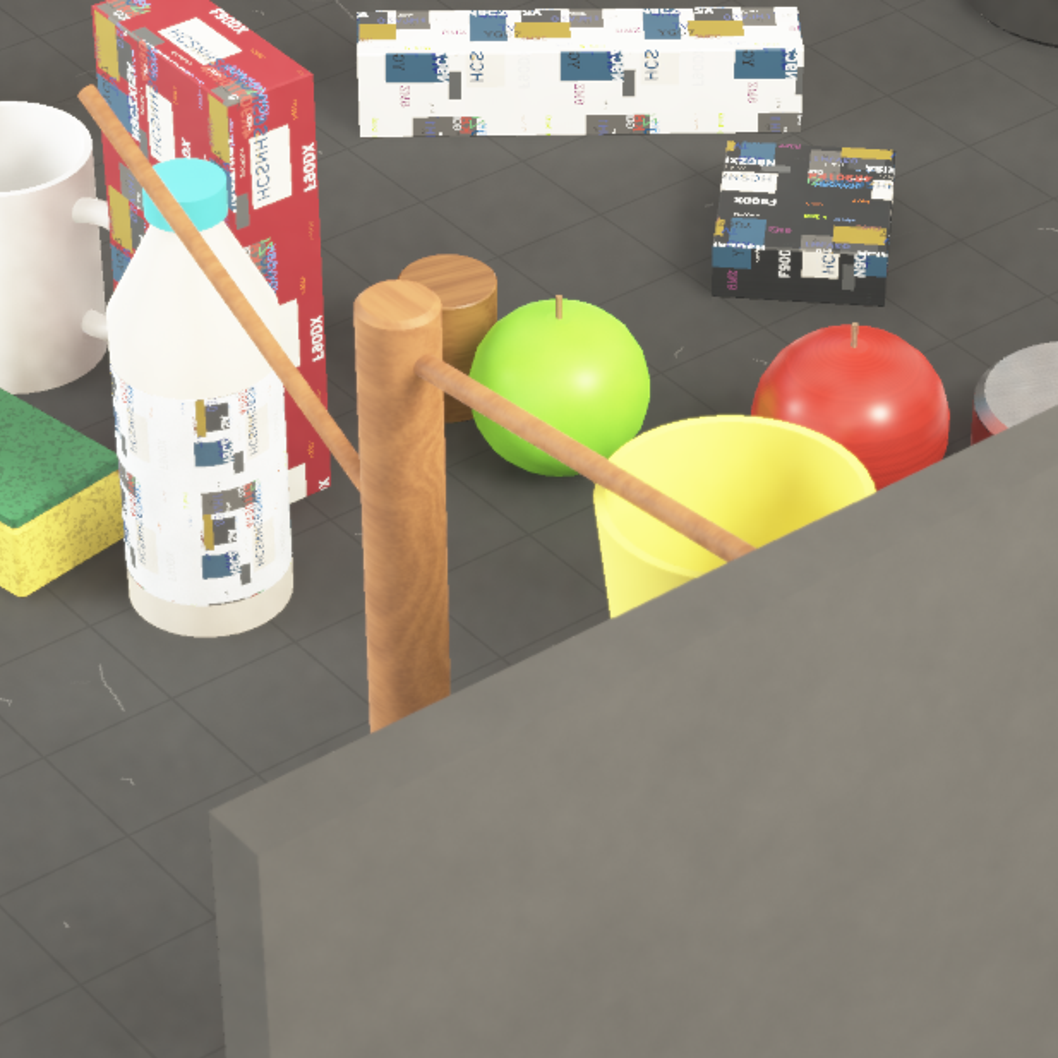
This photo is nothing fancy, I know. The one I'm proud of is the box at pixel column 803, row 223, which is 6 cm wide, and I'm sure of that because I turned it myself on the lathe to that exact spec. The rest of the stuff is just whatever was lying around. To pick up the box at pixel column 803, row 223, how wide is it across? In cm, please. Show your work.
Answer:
Actual size = 6.0 cm (from the question)
No estimate is needed, so the answer is 6.0 cm.
